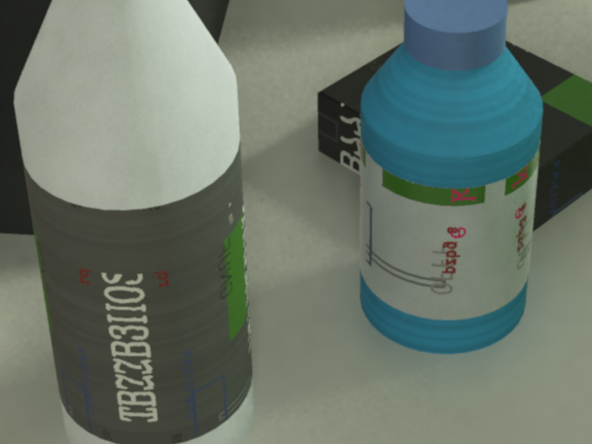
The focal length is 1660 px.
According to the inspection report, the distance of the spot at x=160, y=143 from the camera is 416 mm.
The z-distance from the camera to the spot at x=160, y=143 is 416 mm.
